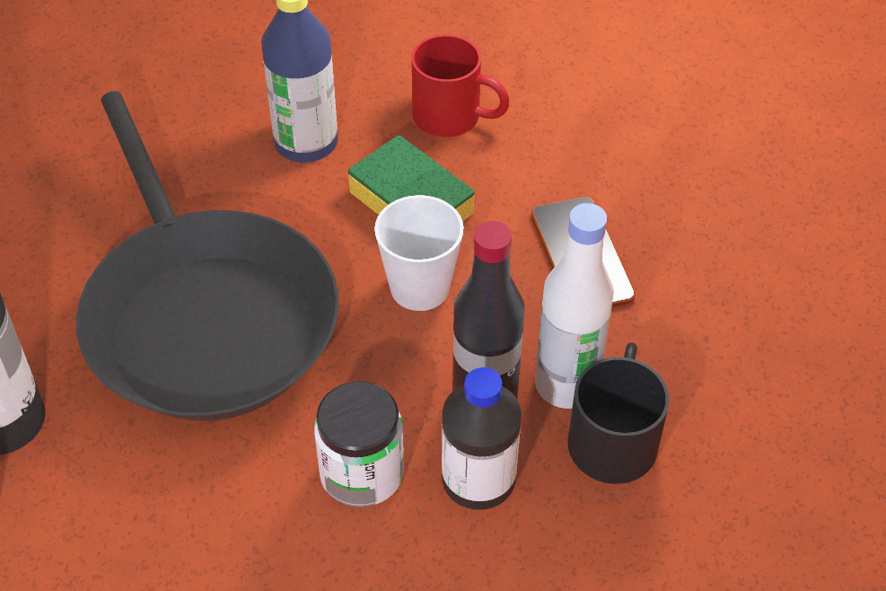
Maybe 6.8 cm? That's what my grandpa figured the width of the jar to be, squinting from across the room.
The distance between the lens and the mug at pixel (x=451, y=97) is 143.3 cm.
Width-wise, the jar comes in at 7.1 cm.
